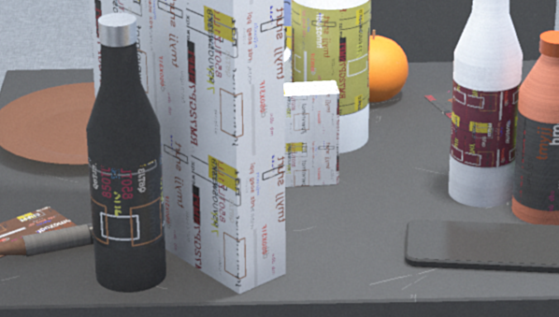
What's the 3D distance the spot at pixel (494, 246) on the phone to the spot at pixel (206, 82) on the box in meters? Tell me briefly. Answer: Straight line: 0.3 m.
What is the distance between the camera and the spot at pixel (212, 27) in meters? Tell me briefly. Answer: Around 1.25 m.
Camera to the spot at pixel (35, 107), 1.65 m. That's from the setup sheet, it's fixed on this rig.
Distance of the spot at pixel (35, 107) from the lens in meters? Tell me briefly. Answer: Depth: 1.65 m.
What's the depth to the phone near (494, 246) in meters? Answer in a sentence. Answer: It's 1.39 m away.
